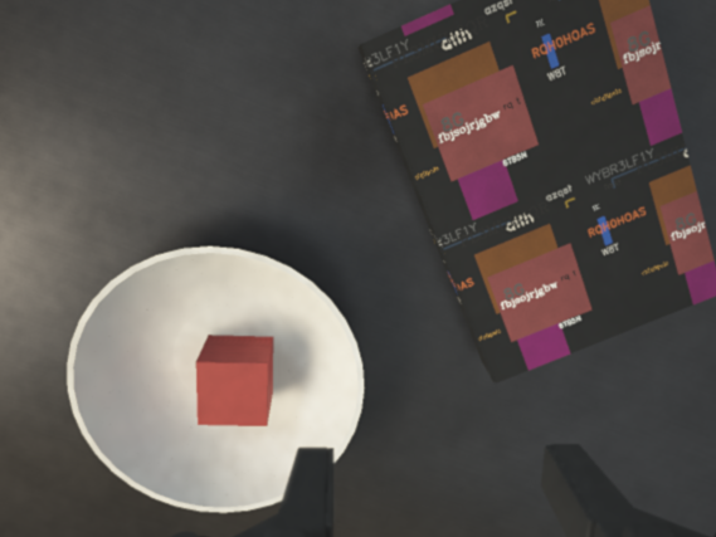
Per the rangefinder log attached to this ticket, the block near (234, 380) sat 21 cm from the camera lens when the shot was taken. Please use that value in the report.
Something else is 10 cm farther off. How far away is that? 31 cm
